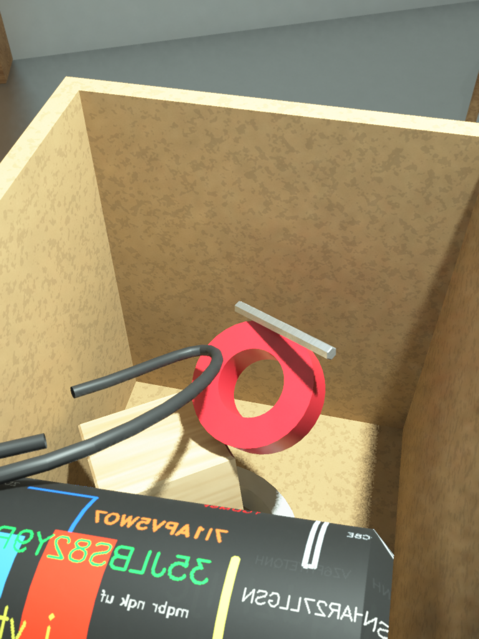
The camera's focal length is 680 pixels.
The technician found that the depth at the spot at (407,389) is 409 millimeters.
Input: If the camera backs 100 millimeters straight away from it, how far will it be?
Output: That would be 509 millimeters.
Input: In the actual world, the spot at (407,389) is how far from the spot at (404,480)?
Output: 54 millimeters
